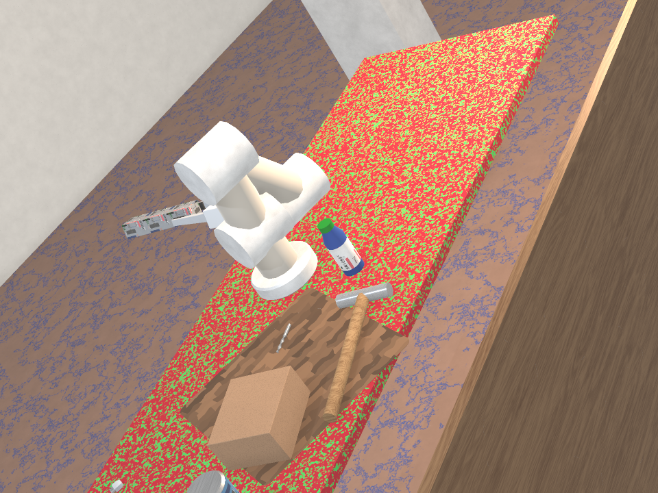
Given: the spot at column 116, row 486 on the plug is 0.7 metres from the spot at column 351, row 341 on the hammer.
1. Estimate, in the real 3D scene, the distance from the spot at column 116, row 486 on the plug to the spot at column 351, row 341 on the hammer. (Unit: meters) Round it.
0.7 metres
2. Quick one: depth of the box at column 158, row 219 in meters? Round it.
about 3.5 metres
